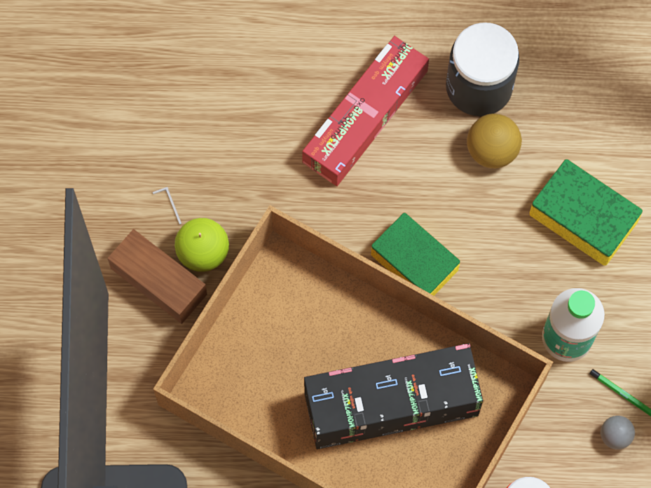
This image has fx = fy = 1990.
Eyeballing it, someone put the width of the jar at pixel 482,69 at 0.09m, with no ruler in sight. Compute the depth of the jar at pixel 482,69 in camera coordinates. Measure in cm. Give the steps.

Real span ≈ 8.2 cm
Opposite edges: (448, 62), (515, 77)
Span in the image = sqrt((515 - 448)^2 + (77 - 62)^2) = 69 px
Depth = focal length * real span / span in the image = 1990 * 8.2 / 69 = 236.5 cm
